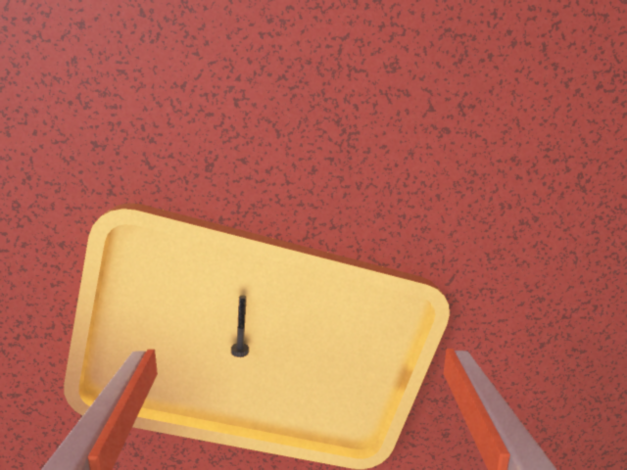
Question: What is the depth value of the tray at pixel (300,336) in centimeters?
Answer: approximately 26 centimetres

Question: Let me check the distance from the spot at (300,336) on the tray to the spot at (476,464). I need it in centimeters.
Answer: approximately 14.4 centimetres

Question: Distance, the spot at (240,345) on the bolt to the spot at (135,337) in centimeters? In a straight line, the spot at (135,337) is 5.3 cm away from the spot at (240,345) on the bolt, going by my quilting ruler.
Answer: 5.3 centimetres

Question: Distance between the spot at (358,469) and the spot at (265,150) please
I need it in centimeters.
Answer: approximately 19.3 centimetres

